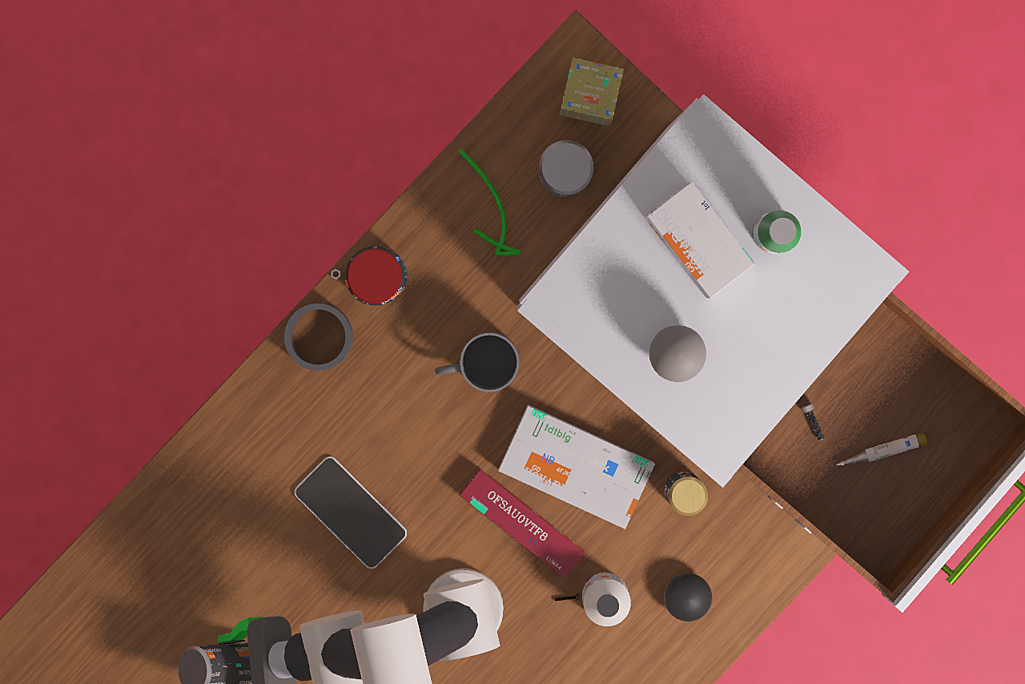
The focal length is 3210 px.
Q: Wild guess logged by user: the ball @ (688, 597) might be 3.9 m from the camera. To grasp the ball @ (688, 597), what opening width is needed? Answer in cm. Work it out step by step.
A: Depth ~ 439.8 cm
Edge pixels: (664, 597), (711, 597)
Apparent size = 711 - 664 = 47 px
Actual size = depth * apparent size / focal length = 439.8 * 47 / 3210 = 6.4 cm
